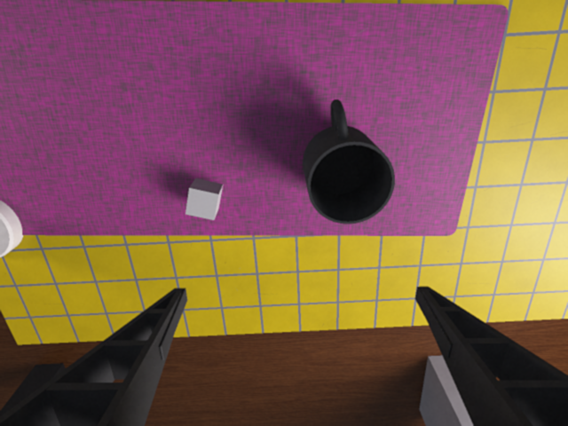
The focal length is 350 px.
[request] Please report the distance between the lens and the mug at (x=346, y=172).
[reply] approximately 44.3 centimeters
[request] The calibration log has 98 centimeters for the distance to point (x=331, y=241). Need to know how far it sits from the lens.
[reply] 98 centimeters
